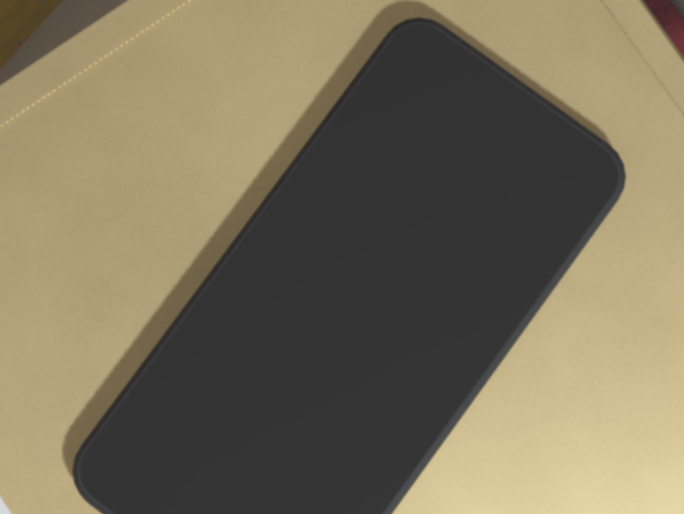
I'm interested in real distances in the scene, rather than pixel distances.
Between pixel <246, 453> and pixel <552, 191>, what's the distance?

approx. 0.098 m

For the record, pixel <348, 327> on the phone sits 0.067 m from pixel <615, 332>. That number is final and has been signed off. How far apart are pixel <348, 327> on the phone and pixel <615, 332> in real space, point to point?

0.067 m

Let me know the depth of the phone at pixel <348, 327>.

approx. 0.421 m

